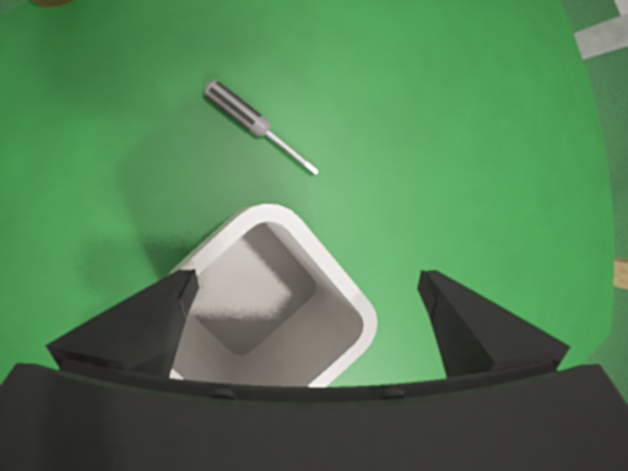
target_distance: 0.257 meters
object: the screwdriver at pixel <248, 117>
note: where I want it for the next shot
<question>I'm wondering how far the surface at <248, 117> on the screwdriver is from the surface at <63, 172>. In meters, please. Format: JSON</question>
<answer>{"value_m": 0.138}</answer>
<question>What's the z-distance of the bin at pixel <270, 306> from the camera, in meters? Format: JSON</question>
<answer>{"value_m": 0.222}</answer>
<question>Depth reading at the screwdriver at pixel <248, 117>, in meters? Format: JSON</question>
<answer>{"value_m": 0.197}</answer>
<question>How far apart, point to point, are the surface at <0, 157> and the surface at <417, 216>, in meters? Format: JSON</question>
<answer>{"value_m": 0.335}</answer>
